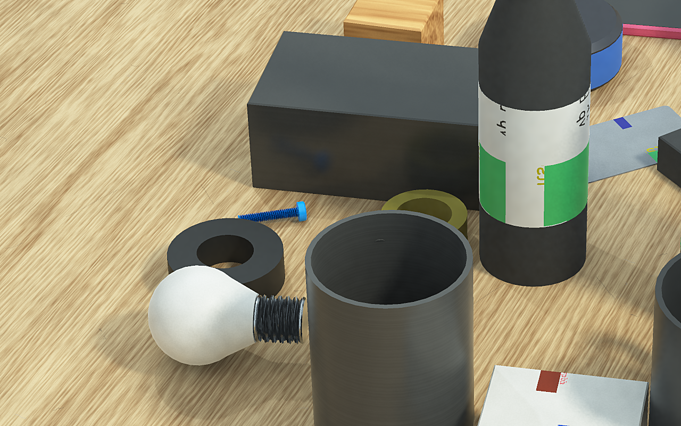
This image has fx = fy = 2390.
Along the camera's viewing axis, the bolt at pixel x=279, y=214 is 138 cm out.
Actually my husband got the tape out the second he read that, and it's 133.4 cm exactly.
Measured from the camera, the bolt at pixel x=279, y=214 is 133.4 cm away.
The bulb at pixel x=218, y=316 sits 120.6 cm from the camera.
